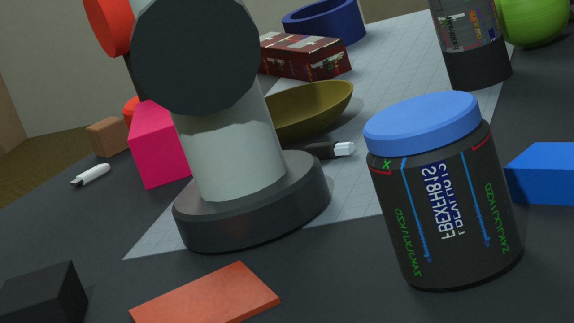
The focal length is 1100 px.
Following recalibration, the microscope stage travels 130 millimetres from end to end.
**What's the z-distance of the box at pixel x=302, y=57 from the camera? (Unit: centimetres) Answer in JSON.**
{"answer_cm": 125}

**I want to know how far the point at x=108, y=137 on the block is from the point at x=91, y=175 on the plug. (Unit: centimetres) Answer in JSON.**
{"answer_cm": 7.7}

